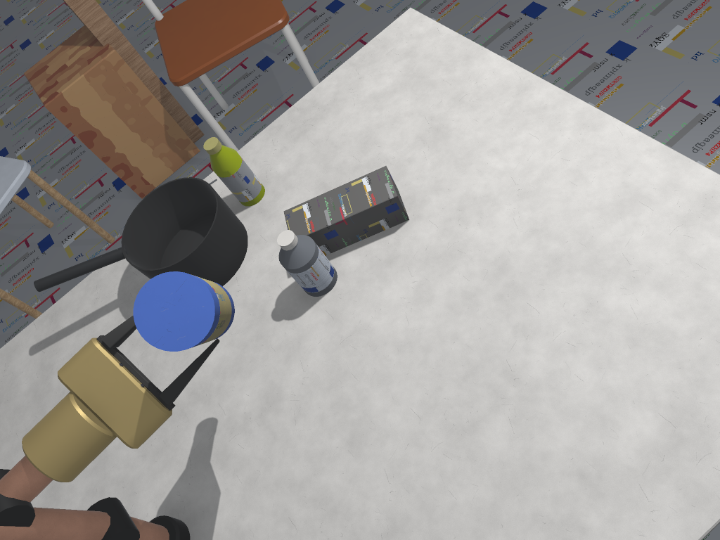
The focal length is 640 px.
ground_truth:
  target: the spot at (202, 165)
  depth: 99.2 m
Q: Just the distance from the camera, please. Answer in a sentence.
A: 99.2 m can't be right. It looks like about 99.2 in.
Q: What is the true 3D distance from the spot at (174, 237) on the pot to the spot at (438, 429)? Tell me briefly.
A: Roughly 26.9 in in a straight line.
